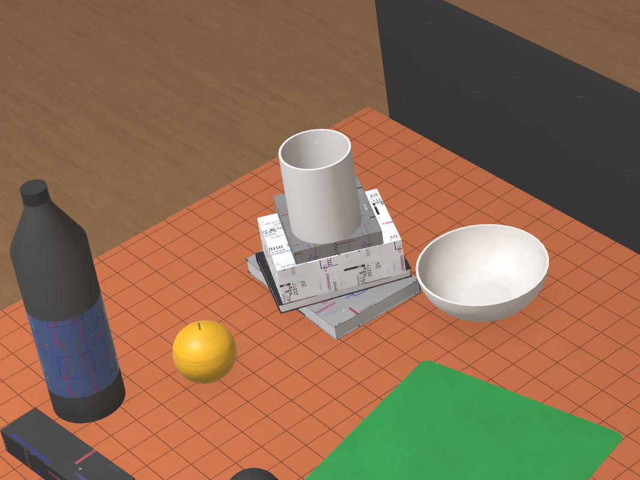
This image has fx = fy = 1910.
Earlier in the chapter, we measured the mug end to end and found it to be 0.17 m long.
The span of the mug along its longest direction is 0.17 m.
